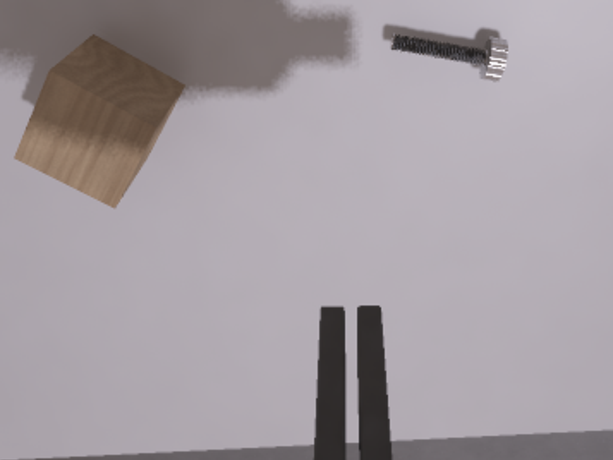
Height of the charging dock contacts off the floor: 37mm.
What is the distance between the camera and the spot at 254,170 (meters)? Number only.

0.261

